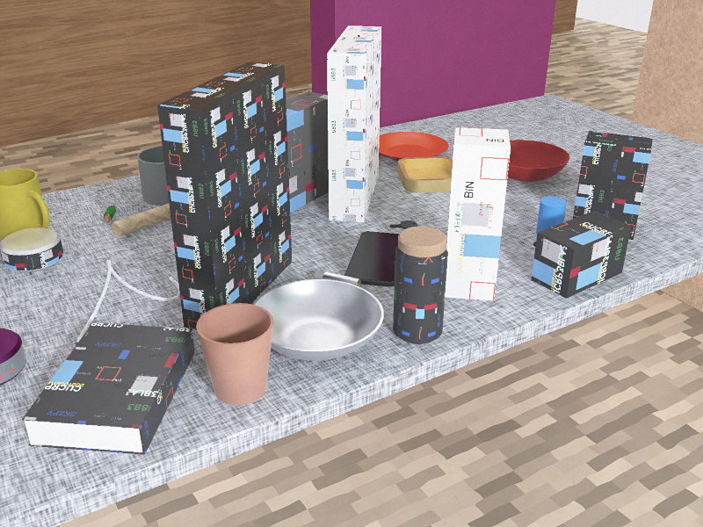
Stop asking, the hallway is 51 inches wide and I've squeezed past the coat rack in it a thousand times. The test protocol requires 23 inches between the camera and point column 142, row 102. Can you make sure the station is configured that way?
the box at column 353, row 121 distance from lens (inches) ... 46.8
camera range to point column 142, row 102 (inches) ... 153.8
